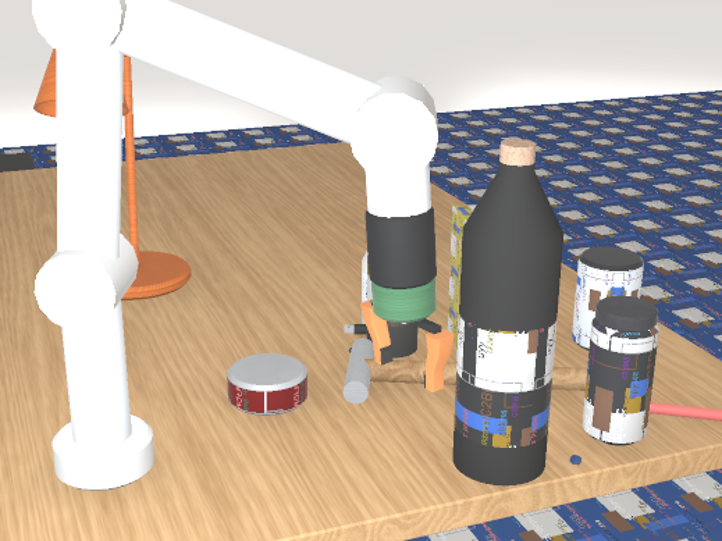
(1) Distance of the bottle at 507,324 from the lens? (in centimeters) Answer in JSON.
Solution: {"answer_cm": 90.6}
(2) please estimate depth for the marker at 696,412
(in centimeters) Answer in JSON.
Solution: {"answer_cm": 107.9}
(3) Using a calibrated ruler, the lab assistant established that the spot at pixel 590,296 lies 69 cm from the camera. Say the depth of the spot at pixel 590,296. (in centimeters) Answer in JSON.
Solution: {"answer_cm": 69}
